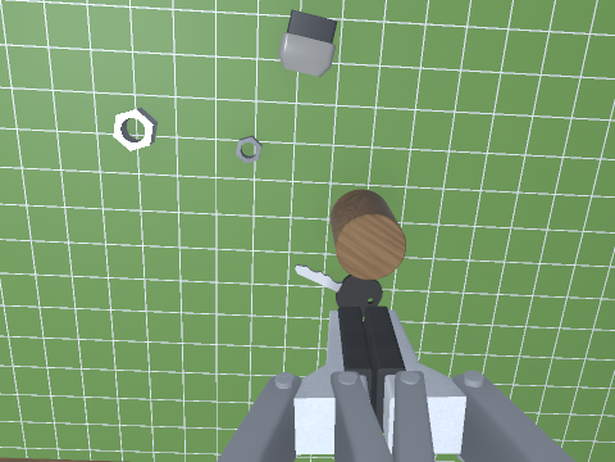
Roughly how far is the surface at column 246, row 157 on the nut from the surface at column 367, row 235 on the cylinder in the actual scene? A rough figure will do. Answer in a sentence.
Going straight from the surface at column 246, row 157 on the nut to the surface at column 367, row 235 on the cylinder covers 8 cm.
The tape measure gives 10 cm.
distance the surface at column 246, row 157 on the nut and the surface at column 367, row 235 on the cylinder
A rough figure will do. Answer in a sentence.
The distance from the surface at column 246, row 157 on the nut to the surface at column 367, row 235 on the cylinder is 10 cm.
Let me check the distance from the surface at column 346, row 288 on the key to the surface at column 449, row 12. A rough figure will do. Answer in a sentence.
A straight line from the surface at column 346, row 288 on the key to the surface at column 449, row 12 would be 20 cm long.
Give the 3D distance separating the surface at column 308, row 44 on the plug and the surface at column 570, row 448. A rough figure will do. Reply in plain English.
Straight-line distance, the surface at column 308, row 44 on the plug to the surface at column 570, row 448: 39 cm.
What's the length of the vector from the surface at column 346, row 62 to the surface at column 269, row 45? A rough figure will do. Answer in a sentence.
Measured in 3D, the distance from the surface at column 346, row 62 to the surface at column 269, row 45 is 5 cm.
